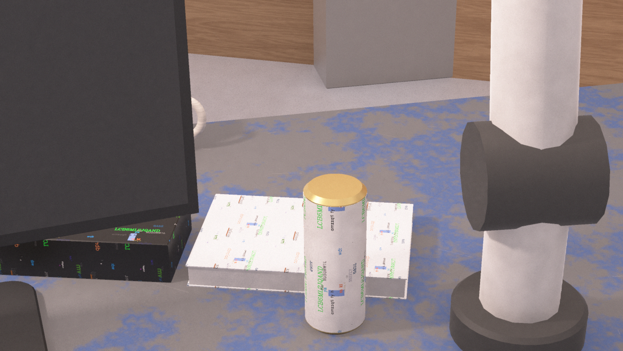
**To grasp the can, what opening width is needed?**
5.2 cm

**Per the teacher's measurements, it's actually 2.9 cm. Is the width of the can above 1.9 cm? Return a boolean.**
true

